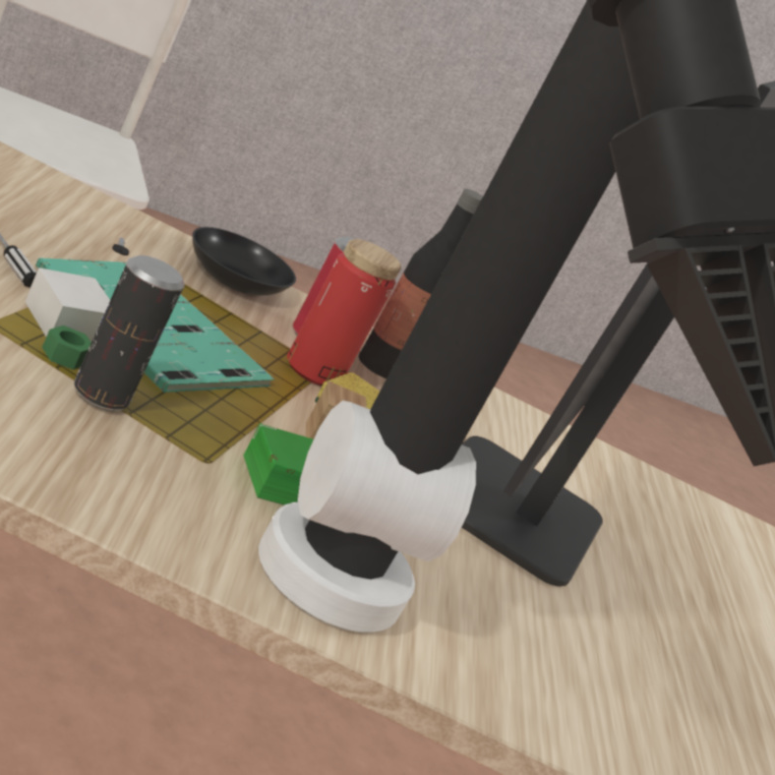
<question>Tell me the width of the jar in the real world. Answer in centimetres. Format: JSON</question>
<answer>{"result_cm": 6.6}</answer>
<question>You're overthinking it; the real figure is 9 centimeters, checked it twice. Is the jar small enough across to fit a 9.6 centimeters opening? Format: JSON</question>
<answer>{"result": true}</answer>
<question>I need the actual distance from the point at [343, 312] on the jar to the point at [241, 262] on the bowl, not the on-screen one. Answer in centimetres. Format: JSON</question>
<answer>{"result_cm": 37.9}</answer>
